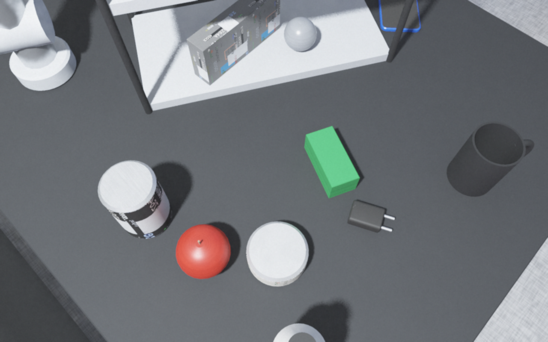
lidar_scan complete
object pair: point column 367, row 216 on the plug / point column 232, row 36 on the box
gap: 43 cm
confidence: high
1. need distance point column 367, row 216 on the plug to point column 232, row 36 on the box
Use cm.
43 cm
